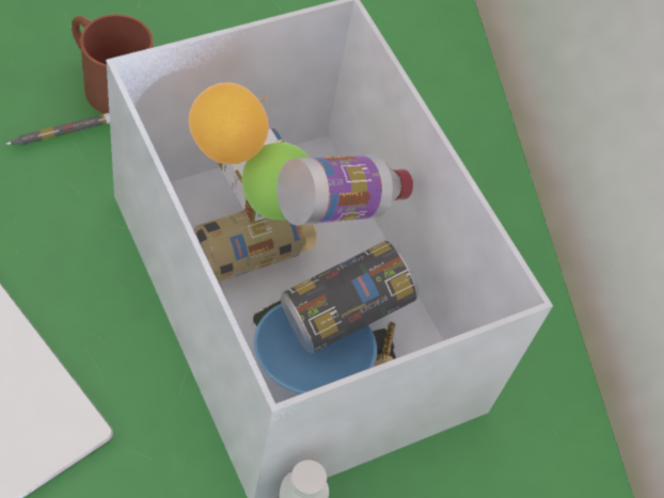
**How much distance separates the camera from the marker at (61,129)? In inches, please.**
48.8 in

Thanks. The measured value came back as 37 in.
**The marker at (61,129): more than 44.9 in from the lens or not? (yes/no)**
no

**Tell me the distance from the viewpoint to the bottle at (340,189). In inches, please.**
30.1 in

